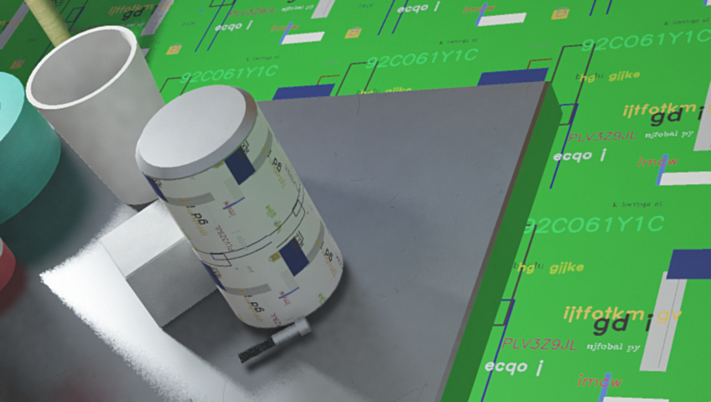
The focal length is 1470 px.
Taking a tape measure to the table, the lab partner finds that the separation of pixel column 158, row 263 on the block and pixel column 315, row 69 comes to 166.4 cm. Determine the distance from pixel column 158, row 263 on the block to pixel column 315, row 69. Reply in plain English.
It comes to 166.4 cm.
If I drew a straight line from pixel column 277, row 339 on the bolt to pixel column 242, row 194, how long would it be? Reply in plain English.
Straight line: 10.9 cm.
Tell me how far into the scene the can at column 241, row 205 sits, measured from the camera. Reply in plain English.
The camera is 85.7 cm from the can at column 241, row 205.
